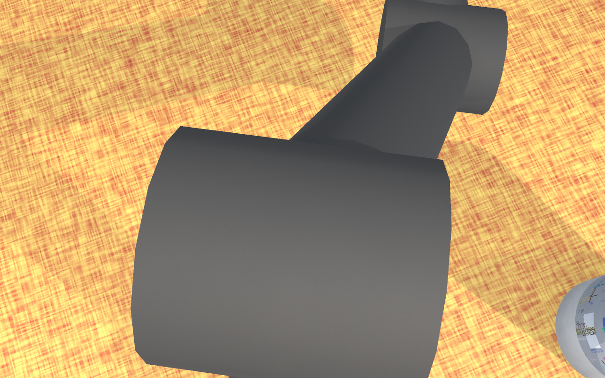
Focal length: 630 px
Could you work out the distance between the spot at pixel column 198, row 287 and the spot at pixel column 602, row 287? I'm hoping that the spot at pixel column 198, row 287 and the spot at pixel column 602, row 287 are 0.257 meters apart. Approx. 0.398 meters.
